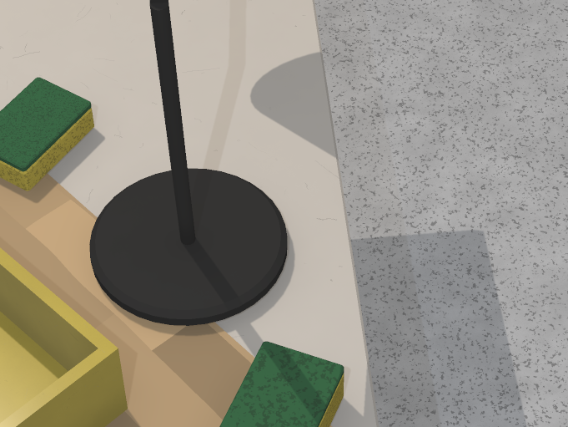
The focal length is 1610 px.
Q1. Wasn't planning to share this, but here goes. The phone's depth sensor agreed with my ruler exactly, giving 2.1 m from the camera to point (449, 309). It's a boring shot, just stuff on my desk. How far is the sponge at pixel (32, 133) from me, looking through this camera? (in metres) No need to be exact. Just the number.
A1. 1.3

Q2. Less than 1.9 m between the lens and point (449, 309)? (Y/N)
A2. N

